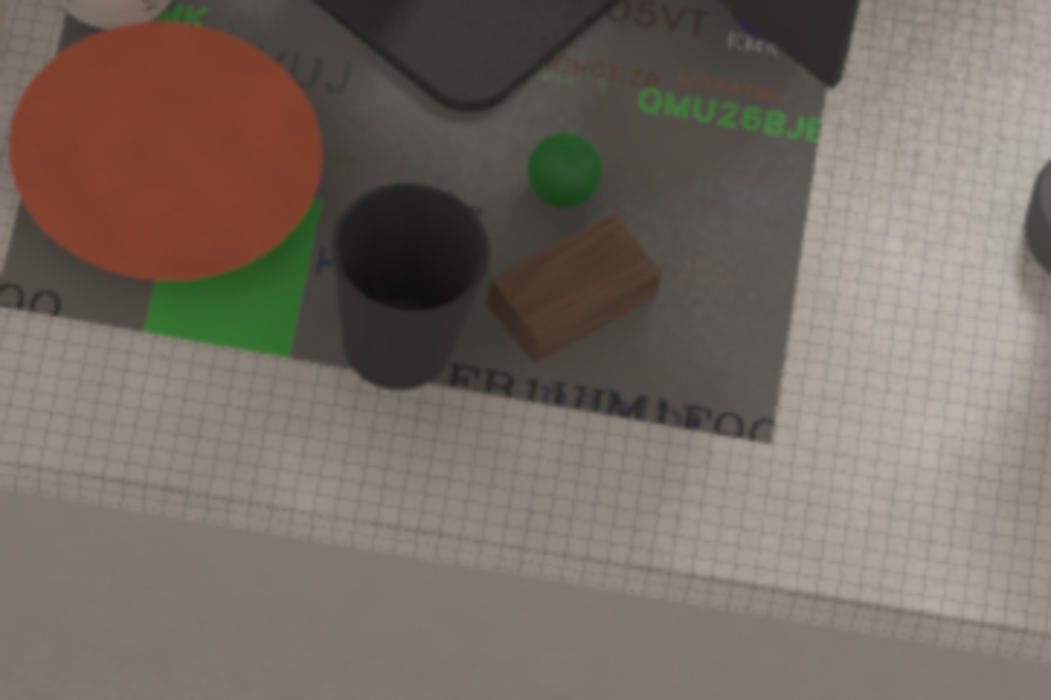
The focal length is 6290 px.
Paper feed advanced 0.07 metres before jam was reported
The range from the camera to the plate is 3.31 metres.
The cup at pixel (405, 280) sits 3.27 metres from the camera.
